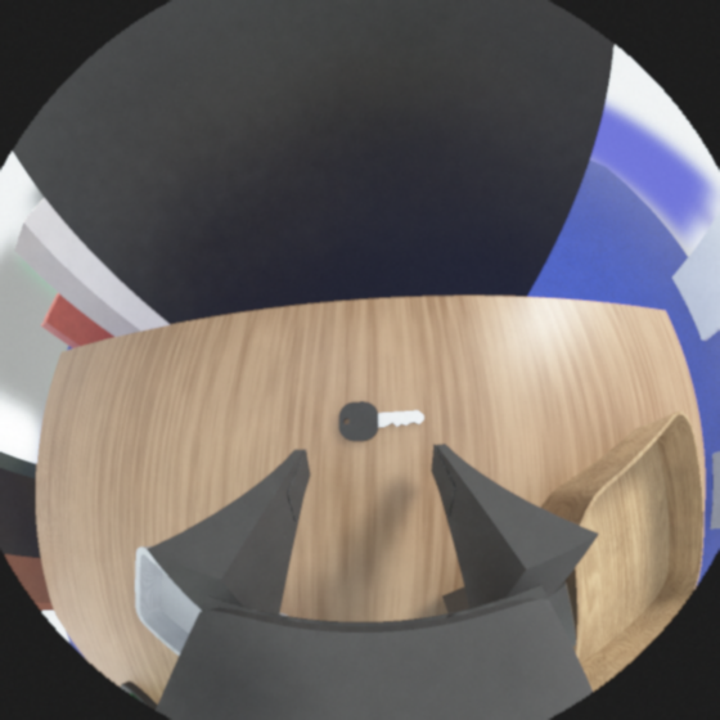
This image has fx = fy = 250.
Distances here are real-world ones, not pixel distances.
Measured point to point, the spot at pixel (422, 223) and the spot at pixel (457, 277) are 18 cm apart.
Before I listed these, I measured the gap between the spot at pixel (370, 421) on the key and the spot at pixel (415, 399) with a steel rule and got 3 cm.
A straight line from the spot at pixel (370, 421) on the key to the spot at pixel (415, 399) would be 3 cm long.
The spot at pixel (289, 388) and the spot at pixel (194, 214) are 43 cm apart.
